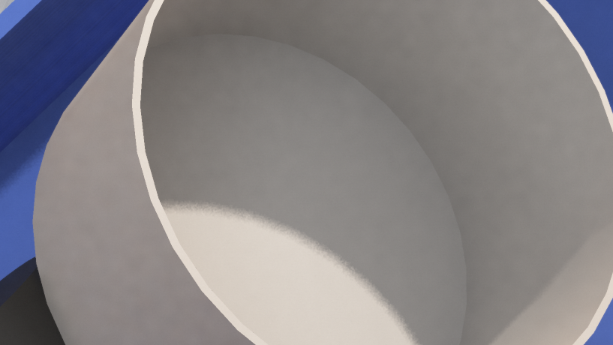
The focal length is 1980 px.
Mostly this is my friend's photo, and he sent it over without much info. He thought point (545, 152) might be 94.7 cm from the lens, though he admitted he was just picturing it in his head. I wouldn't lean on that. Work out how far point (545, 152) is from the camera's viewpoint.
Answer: 79 cm
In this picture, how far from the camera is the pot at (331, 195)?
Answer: 82.3 cm
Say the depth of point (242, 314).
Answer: 78.3 cm
